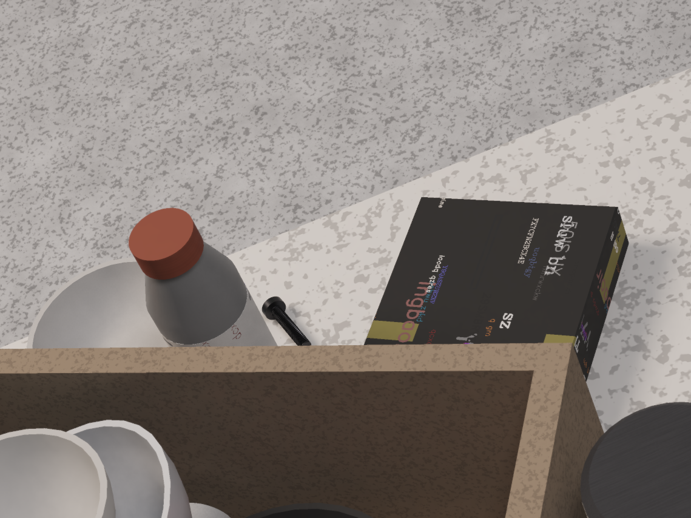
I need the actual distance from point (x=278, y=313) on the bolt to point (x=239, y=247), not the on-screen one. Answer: 1.173 metres.
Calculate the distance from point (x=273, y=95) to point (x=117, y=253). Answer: 0.263 metres.
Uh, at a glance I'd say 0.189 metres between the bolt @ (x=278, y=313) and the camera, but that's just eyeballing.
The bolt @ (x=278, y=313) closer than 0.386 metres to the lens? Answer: No.
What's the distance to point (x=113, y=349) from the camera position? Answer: 0.834 metres.
